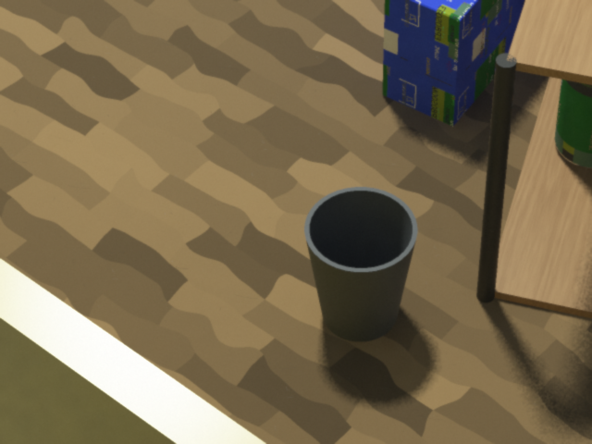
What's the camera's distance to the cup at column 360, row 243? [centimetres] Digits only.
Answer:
129.9
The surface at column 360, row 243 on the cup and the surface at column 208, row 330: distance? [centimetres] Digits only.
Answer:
11.3
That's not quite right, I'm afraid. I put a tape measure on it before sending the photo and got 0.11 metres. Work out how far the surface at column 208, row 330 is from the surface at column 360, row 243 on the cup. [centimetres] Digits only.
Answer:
11
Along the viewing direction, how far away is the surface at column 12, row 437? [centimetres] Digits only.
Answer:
79.1
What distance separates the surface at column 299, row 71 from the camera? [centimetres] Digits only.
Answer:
142
